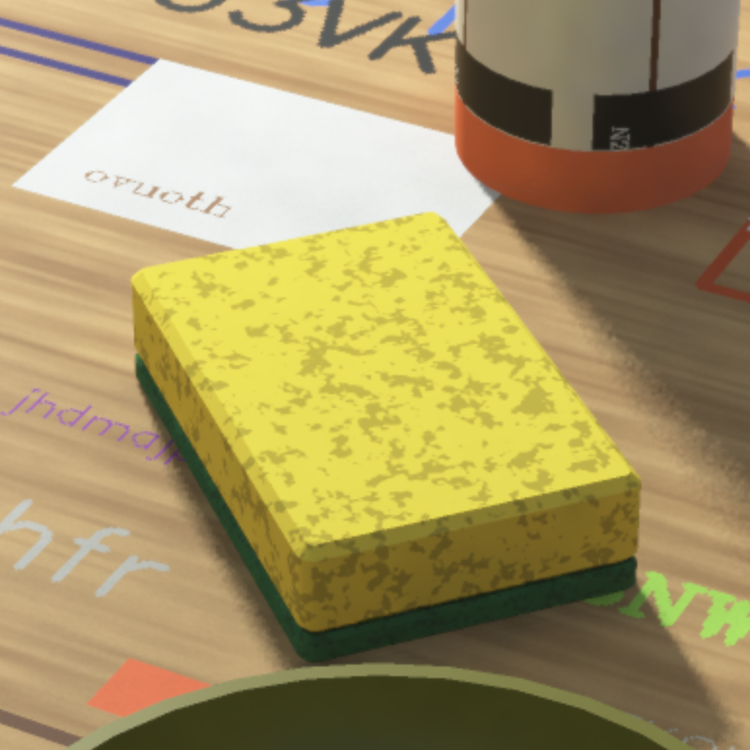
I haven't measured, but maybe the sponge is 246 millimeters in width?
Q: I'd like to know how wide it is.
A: 72 millimeters
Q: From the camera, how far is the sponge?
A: 652 millimeters
